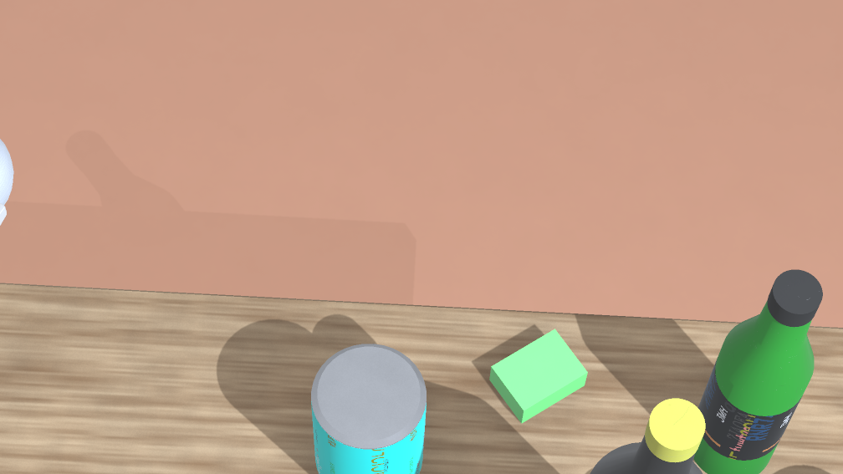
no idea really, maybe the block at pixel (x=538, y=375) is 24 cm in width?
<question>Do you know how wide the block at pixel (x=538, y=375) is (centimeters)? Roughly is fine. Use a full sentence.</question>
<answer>The width of the block at pixel (x=538, y=375) is 6 cm.</answer>
